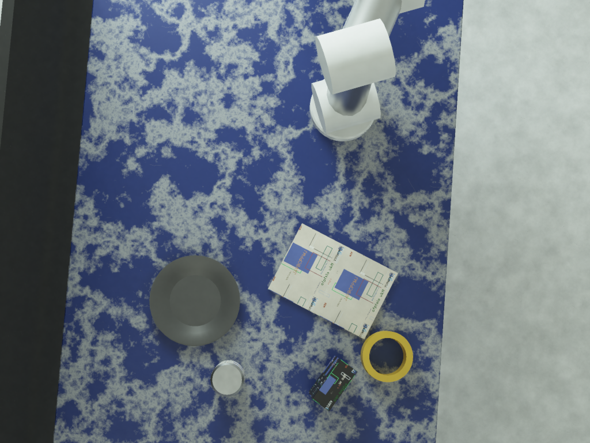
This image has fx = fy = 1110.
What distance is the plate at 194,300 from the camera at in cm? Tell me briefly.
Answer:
About 231 cm.
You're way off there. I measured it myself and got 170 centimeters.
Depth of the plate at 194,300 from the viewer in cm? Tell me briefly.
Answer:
170 cm, as you mentioned.
